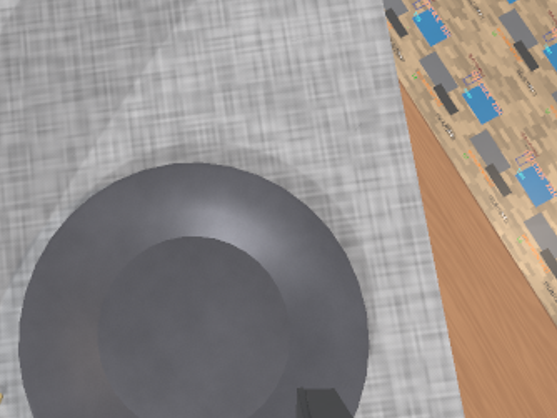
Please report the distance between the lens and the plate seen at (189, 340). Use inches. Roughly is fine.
16
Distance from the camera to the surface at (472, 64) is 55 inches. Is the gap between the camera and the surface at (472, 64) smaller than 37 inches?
no
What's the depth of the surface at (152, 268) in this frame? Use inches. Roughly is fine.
16
